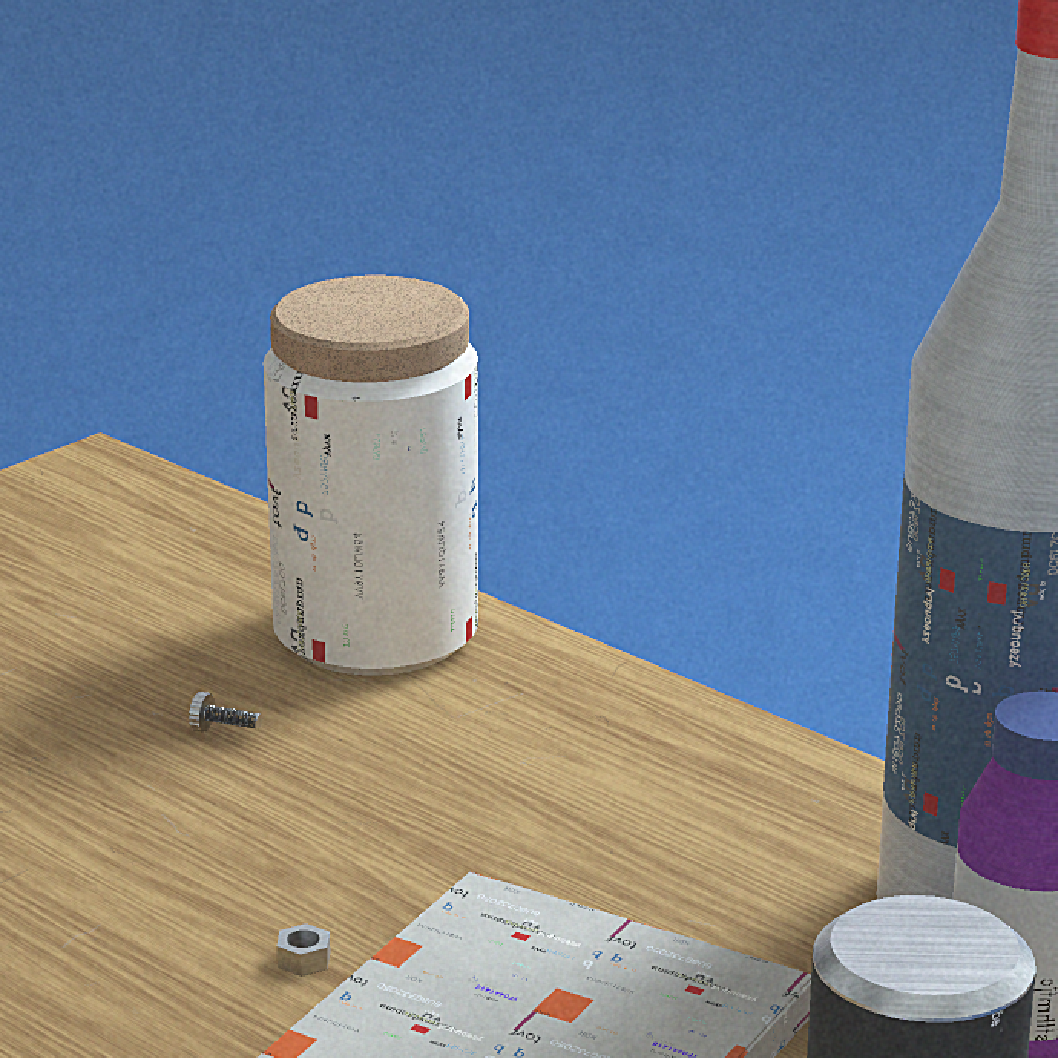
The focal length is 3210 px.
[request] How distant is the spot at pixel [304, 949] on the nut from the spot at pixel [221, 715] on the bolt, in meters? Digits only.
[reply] 0.162
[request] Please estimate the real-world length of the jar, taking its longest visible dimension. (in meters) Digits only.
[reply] 0.146
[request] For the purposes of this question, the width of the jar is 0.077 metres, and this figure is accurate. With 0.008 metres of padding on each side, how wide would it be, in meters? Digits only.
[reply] 0.093
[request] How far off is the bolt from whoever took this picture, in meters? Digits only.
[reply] 1.156
